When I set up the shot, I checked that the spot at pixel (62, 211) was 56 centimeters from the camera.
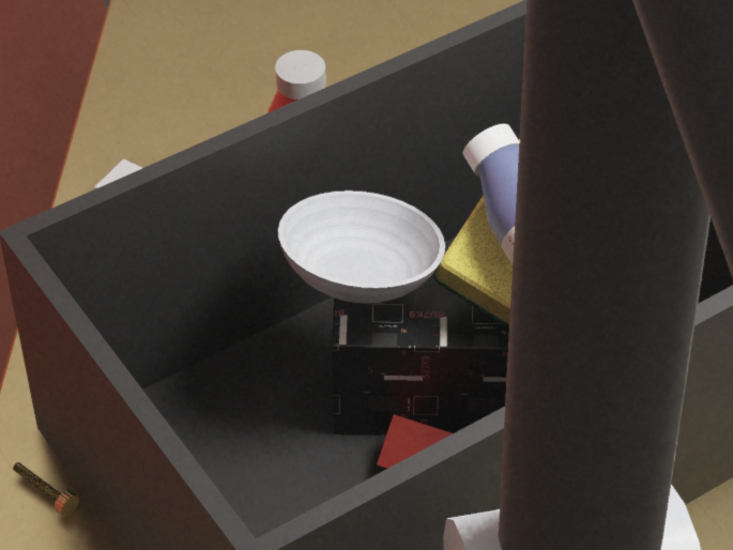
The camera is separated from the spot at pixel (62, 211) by 56 centimeters.
